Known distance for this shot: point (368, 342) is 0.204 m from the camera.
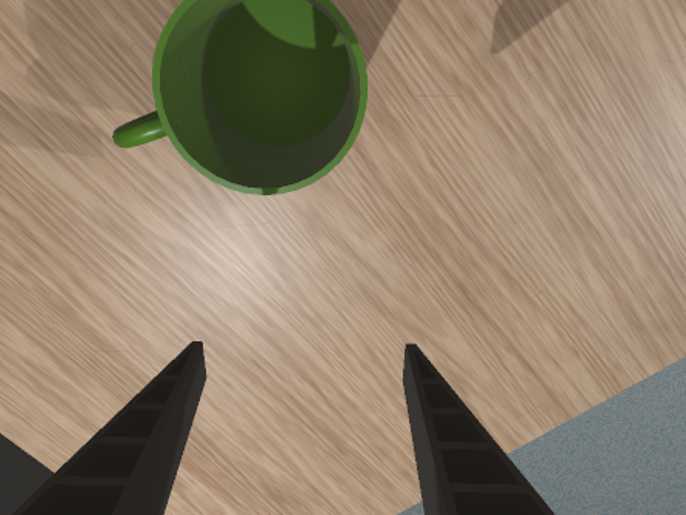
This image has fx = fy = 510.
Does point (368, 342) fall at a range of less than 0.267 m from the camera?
Yes
